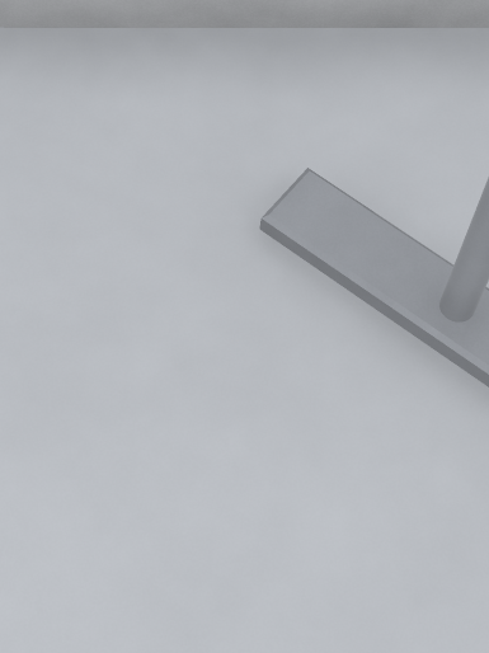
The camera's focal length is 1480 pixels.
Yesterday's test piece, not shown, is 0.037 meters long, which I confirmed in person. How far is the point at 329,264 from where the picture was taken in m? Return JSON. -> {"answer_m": 0.563}
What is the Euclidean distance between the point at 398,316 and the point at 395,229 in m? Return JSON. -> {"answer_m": 0.035}
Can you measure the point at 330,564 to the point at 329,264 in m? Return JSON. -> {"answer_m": 0.116}
